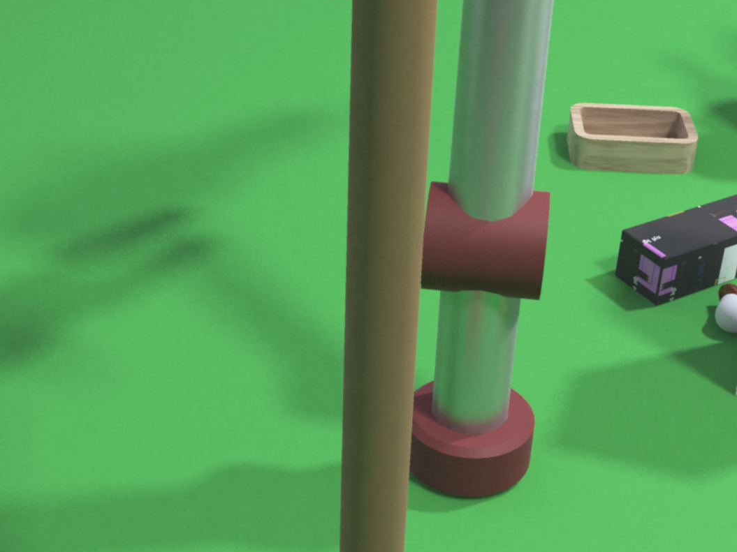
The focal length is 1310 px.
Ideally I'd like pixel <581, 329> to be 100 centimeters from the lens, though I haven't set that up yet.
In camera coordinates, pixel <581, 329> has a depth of 85.2 centimeters.
